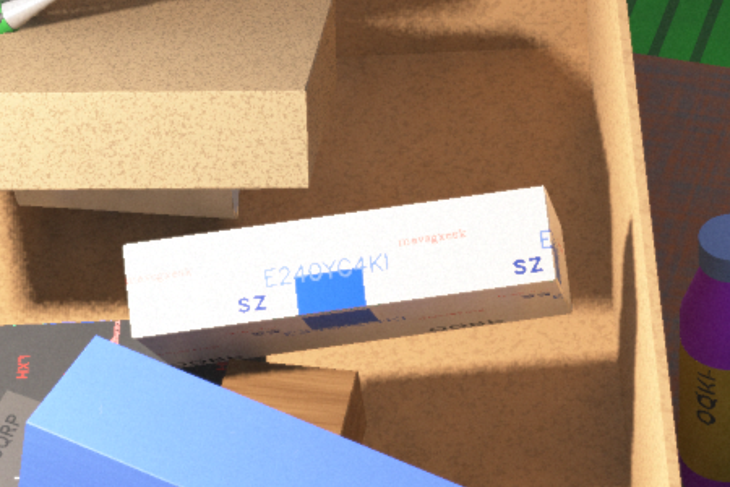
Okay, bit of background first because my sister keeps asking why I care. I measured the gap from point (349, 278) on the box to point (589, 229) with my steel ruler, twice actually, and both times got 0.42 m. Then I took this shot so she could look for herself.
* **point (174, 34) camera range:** 2.06 m
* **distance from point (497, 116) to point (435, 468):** 0.35 m
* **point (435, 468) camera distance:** 2.05 m
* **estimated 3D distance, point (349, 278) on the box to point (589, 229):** 0.42 m
